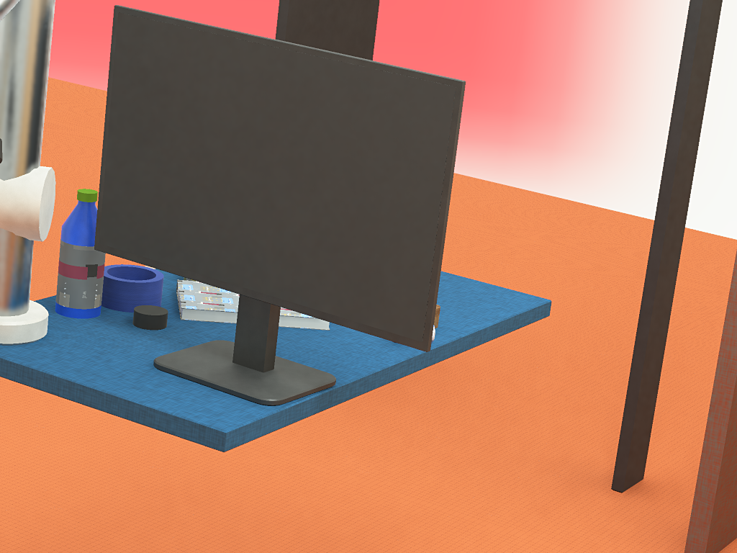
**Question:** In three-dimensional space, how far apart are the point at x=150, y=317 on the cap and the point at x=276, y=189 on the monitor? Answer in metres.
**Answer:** 0.36 metres.

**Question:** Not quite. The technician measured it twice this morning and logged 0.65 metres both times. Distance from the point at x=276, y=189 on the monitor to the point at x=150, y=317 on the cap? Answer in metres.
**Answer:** 0.65 metres.

